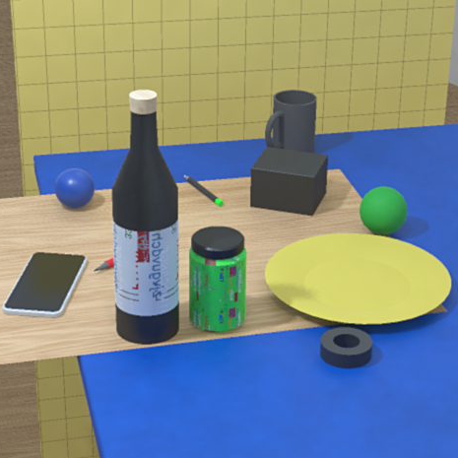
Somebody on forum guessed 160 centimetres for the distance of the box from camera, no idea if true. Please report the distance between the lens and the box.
184 centimetres

